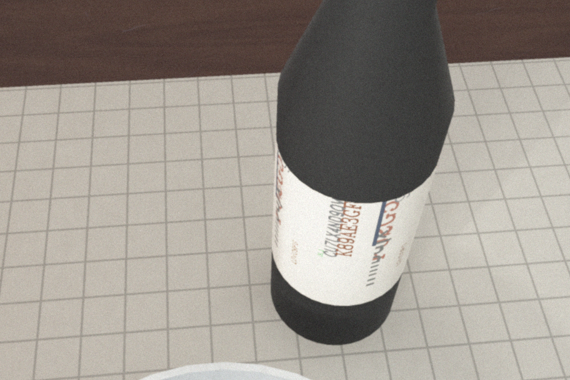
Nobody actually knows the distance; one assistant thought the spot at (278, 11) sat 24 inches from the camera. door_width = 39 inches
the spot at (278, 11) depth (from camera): 28.6 inches
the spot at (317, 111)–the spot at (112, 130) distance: 8.5 inches
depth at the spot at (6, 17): 27.5 inches
